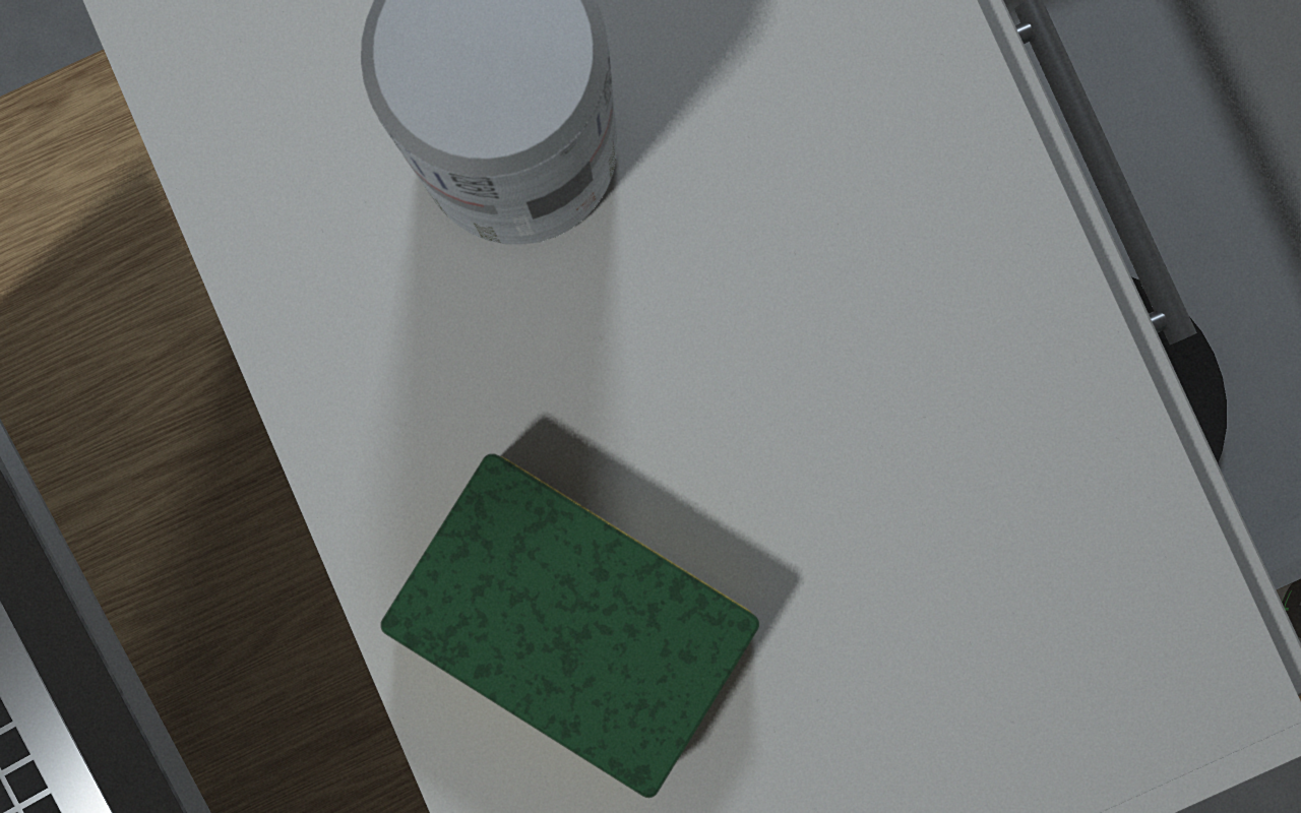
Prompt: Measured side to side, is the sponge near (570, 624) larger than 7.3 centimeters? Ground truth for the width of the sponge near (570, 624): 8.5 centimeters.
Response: yep

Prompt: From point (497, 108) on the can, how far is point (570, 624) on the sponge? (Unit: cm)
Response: around 21.6 centimeters

